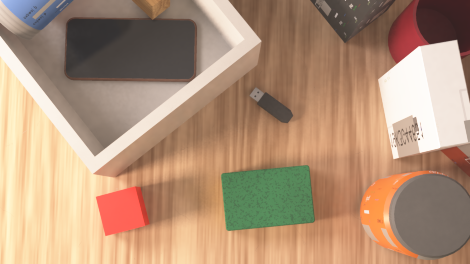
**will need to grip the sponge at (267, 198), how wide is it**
6 centimeters.

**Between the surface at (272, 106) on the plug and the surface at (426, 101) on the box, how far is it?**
20.1 centimeters.

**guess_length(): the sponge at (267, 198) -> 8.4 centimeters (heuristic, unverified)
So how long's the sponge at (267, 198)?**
9.2 centimeters.

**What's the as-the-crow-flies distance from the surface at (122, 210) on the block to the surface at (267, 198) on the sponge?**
15 centimeters.

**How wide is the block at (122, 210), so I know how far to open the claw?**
4.7 centimeters.

